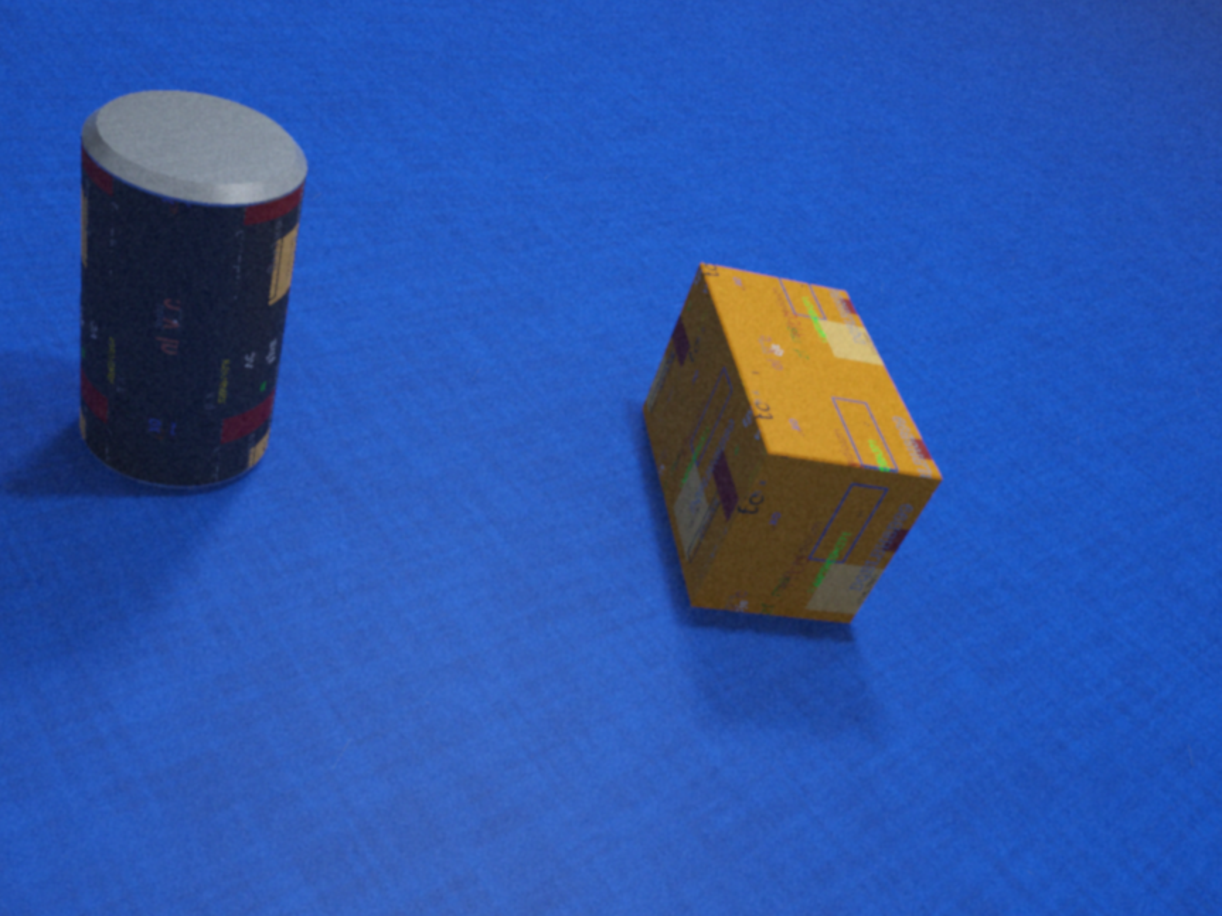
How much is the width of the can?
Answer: The true width of the can is 0.064 meters.
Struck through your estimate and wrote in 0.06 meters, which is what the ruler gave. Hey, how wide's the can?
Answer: For the can, the width is 0.06 meters.
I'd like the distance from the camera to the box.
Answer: In camera coordinates, the box has a depth of 0.372 meters.
